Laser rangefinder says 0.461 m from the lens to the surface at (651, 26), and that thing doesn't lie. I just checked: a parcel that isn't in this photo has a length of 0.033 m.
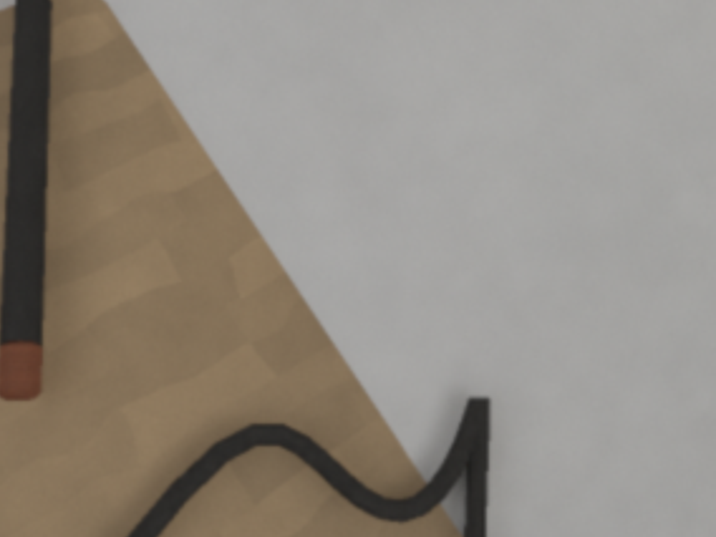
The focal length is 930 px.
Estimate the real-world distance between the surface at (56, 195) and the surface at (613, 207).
0.236 m
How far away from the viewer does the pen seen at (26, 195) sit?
0.312 m
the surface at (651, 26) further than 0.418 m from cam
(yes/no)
yes
